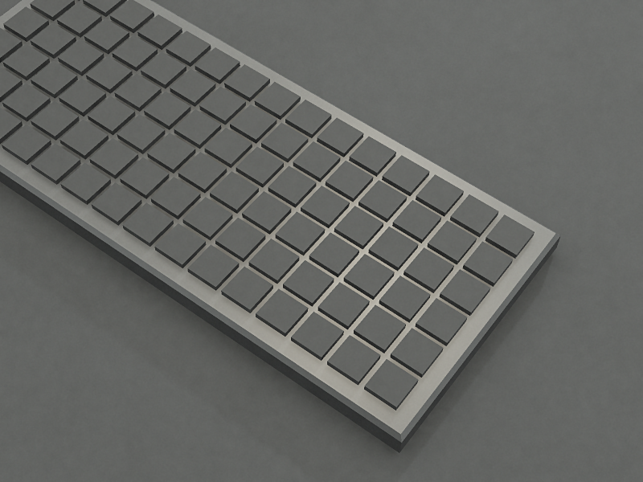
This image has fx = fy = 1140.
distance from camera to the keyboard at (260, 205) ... 52.2 centimetres
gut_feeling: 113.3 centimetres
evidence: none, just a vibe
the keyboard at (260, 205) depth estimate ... 52.2 centimetres
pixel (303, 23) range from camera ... 61.4 centimetres
